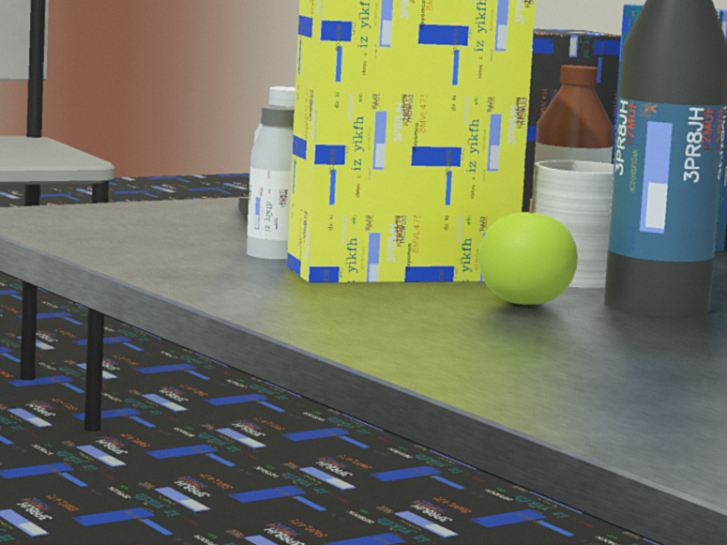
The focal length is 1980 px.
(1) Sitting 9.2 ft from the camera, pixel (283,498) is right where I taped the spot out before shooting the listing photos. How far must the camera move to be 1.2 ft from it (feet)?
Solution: 8 ft
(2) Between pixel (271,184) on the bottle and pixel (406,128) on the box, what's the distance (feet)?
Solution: 0.4 ft
